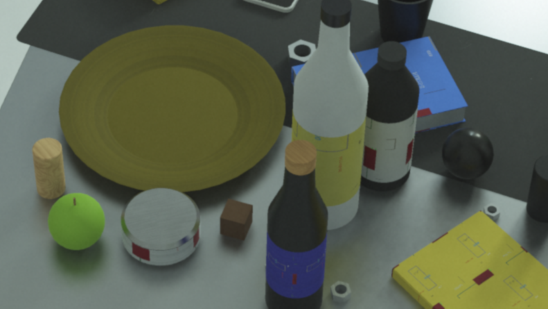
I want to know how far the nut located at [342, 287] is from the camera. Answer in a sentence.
Seen from the camera, the nut located at [342, 287] lies at a depth of 1.81 m.
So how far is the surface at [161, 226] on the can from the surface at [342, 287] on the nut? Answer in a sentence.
Between the surface at [161, 226] on the can and the surface at [342, 287] on the nut, the distance is 0.2 m.
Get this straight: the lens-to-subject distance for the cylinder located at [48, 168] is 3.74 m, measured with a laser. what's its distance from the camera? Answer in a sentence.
The camera is separated from the cylinder located at [48, 168] by 3.74 m.
